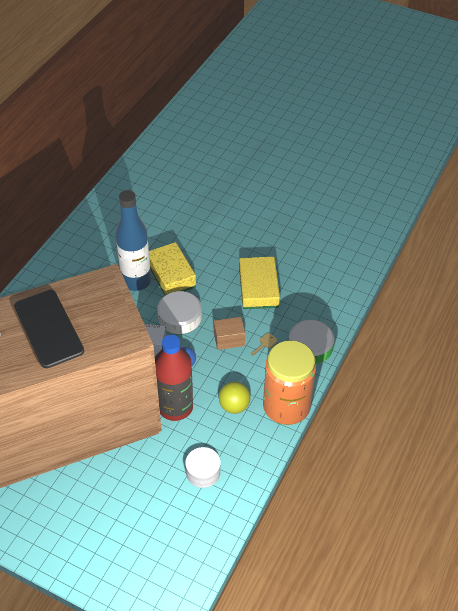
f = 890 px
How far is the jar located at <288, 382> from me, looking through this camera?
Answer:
1.48 metres
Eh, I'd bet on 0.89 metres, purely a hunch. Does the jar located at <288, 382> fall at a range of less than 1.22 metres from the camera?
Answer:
nope
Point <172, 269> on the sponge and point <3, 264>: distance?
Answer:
0.44 metres
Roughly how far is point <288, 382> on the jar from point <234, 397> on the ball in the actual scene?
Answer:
0.12 metres
